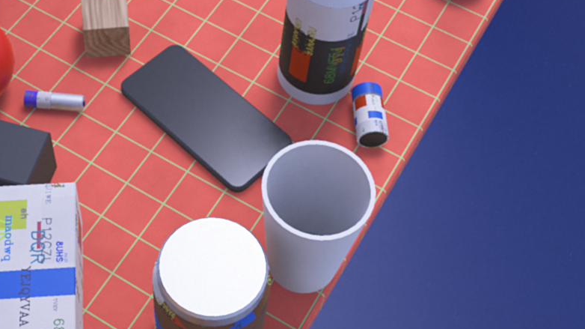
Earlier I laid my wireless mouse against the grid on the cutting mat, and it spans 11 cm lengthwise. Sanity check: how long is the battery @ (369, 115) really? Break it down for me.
Distance from the camera: about 82.8 cm
Endpoints: (365, 82), (374, 147)
Span in pixels = sqrt((374 - 365)^2 + (147 - 82)^2) = 66 px
Focal length: about 990 px
Physical span = distance from the camera * span in pixels / focal length = 82.8 * 66 / 990 = 5.5 cm
